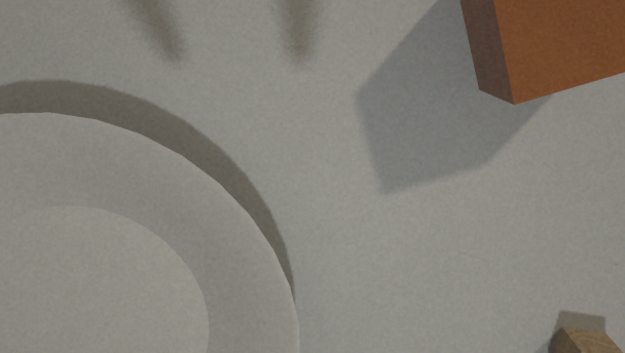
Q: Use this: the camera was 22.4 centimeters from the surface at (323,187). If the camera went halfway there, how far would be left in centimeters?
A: 11.2
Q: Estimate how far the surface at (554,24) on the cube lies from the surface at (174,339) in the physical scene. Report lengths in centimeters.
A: 19.4
